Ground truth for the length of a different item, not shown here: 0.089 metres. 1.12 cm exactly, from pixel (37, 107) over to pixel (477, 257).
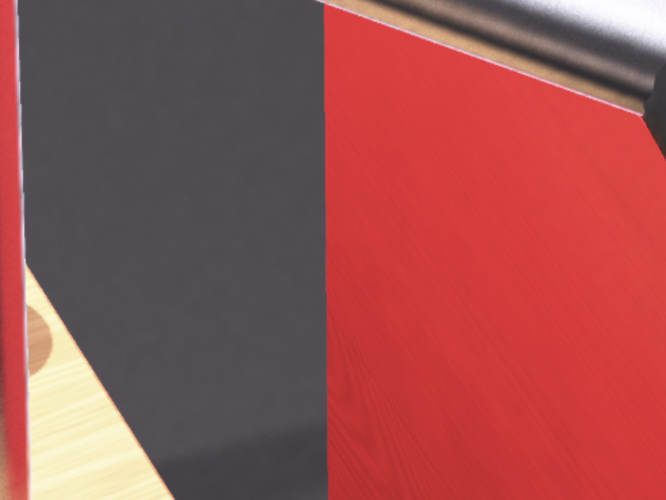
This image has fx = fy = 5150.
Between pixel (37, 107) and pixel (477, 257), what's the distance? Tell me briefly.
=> 1.12 cm can't be right. It looks like about 1.12 metres.
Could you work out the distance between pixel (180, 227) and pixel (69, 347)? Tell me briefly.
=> That's roughly 0.94 metres.
